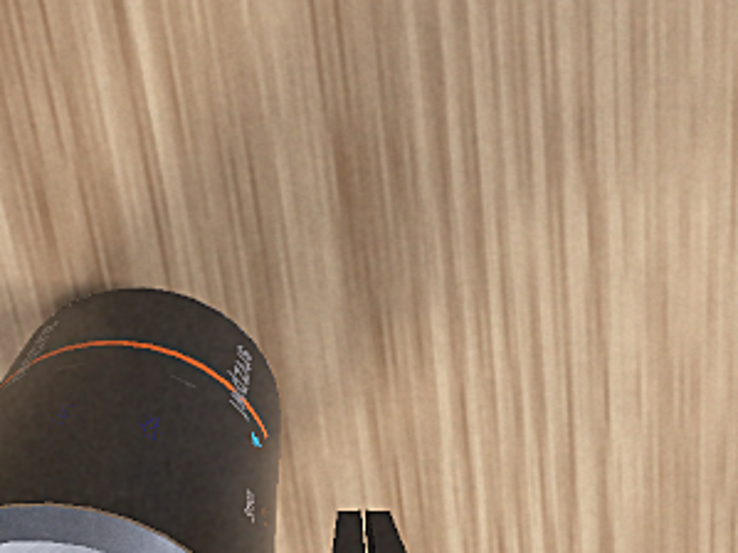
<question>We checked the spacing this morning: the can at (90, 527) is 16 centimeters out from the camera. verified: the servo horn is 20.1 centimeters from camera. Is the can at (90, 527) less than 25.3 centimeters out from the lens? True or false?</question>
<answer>true</answer>
